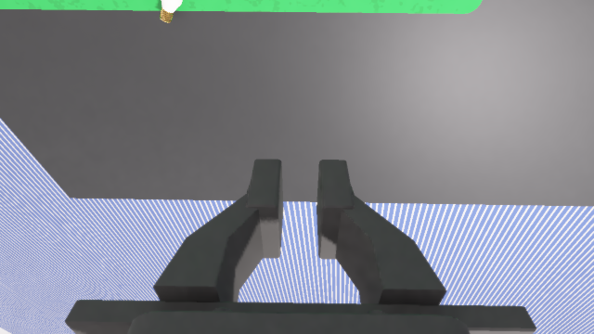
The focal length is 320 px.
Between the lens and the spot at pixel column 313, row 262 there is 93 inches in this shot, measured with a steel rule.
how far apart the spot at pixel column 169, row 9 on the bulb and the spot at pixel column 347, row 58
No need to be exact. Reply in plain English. Going straight from the spot at pixel column 169, row 9 on the bulb to the spot at pixel column 347, row 58 covers 7 inches.
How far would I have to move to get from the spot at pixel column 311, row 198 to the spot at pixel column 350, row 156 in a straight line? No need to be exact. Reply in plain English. In the real scene, the spot at pixel column 311, row 198 and the spot at pixel column 350, row 156 are separated by 4 inches, point to point.
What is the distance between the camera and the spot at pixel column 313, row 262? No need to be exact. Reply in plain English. Relative to the camera, the spot at pixel column 313, row 262 sits at a depth of 93 inches.
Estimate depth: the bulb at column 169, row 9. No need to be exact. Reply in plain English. In camera coordinates, the bulb at column 169, row 9 has a depth of 12 inches.
